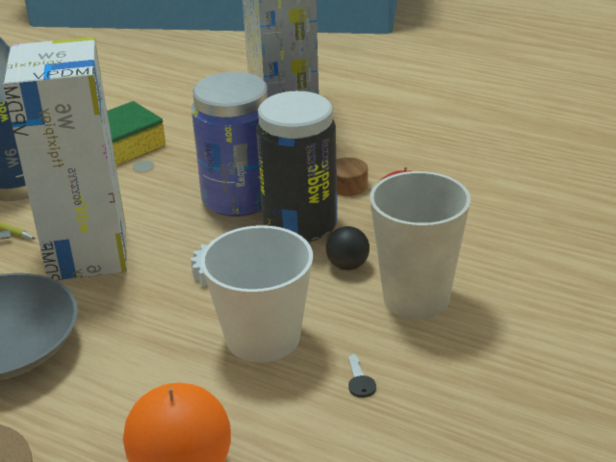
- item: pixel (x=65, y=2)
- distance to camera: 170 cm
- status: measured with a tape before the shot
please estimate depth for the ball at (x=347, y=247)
108.5 cm.
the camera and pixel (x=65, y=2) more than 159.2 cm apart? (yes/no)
Yes.
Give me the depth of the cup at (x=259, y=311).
94.2 cm.
